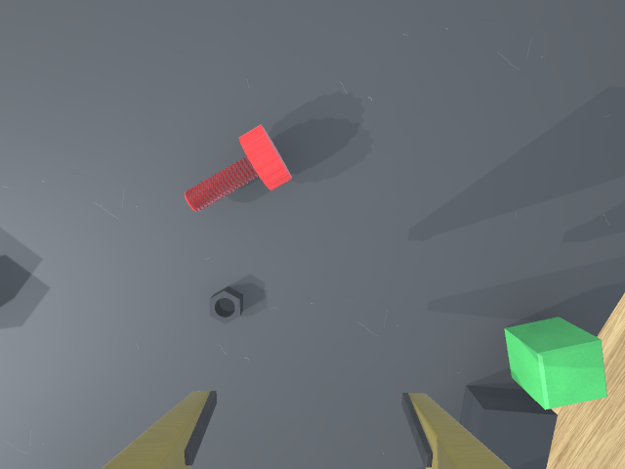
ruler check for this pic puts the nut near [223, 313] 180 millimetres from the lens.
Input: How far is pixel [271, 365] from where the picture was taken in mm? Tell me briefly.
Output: The camera is 189 millimetres from pixel [271, 365].
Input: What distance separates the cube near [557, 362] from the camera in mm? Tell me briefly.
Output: 156 millimetres from the camera.
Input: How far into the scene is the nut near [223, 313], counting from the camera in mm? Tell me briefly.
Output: I'll go with the given 180 millimetres.
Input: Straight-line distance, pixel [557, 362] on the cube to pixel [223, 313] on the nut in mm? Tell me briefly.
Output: It comes to 165 millimetres.
